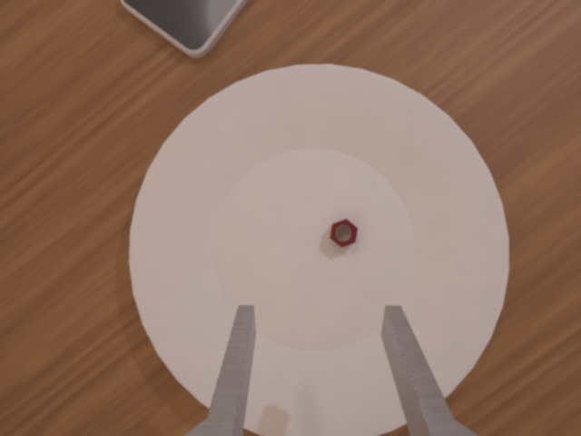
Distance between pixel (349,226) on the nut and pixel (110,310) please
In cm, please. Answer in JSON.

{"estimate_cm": 17.4}

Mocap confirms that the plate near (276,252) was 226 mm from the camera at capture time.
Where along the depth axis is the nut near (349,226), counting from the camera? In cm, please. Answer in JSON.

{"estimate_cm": 21.5}

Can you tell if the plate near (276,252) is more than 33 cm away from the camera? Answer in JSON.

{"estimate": false}

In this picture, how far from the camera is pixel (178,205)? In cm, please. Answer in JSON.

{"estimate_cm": 22.4}

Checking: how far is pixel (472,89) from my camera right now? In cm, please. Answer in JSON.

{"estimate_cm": 22.5}

